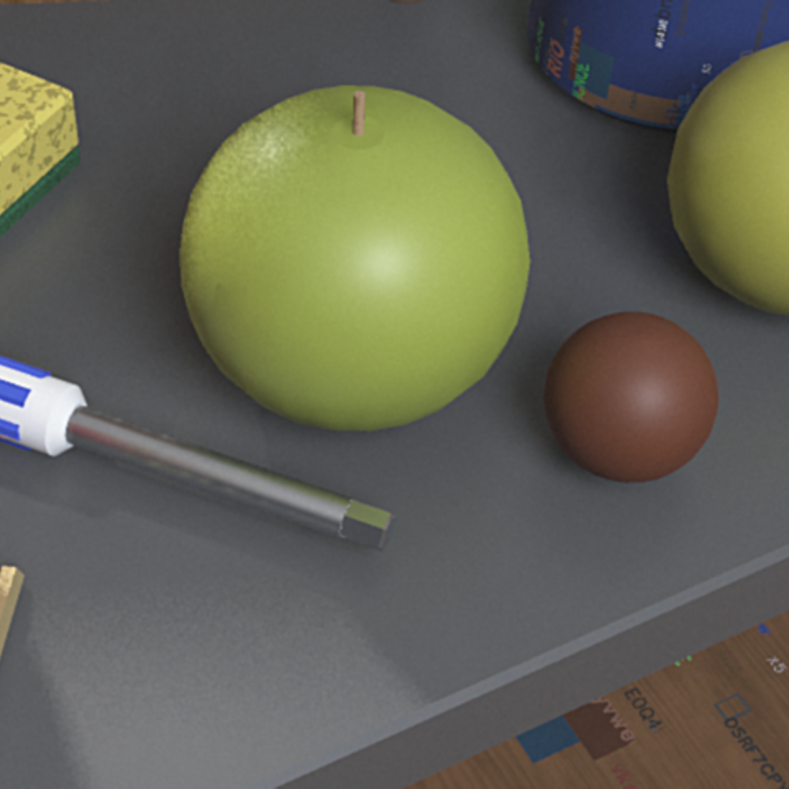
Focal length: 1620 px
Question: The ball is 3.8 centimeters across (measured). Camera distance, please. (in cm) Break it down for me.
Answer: Physical size = 3.8 cm, as given
Edge pixels: (544, 396), (717, 396)
Size in pixels = 717 - 544 = 173 px
Distance from the camera = focal length × physical size / size in pixels = 1620 × 3.8 / 173 = 35.6 cm
